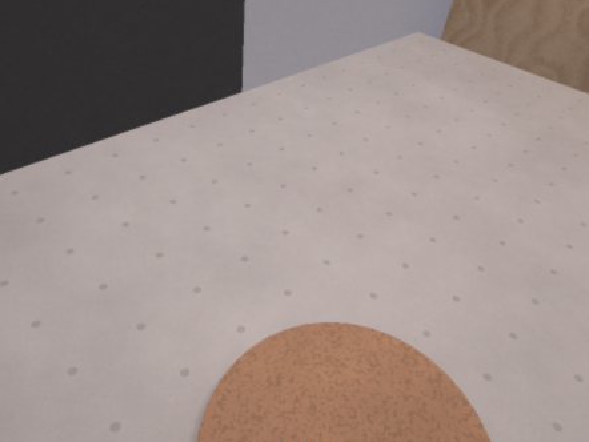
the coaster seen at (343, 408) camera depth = 15.1 cm
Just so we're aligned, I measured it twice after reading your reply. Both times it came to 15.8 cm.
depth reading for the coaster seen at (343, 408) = 15.8 cm
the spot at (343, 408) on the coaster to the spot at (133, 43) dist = 57.9 cm
